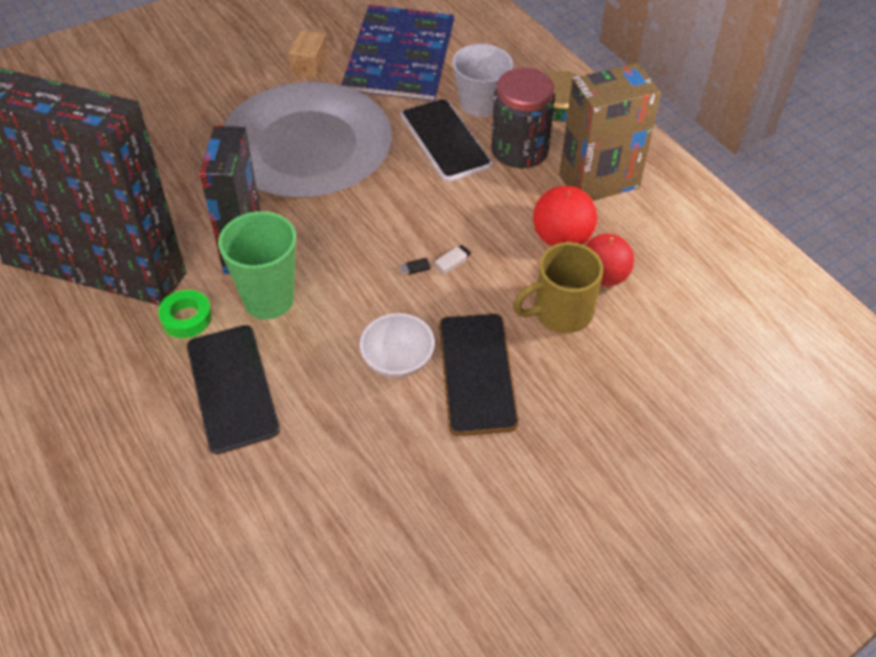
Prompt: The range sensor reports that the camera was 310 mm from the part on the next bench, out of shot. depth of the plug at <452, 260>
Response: 1245 mm

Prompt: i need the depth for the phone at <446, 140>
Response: 1399 mm

